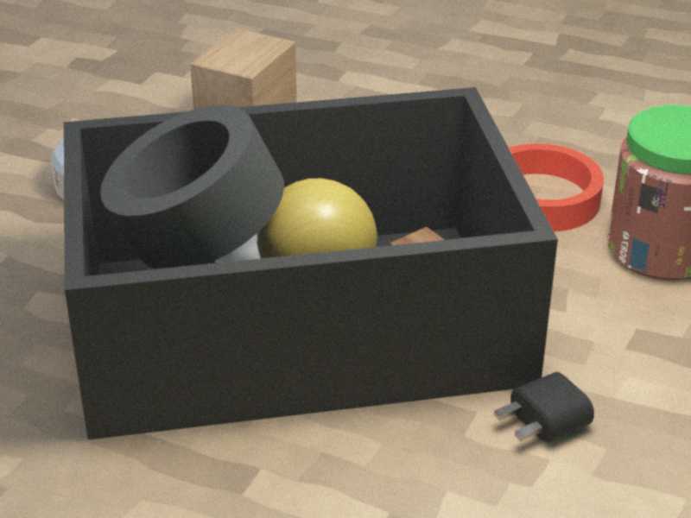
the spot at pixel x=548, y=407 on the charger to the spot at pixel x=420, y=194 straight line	9.3 inches.
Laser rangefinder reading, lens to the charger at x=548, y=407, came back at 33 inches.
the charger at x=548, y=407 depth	33 inches.
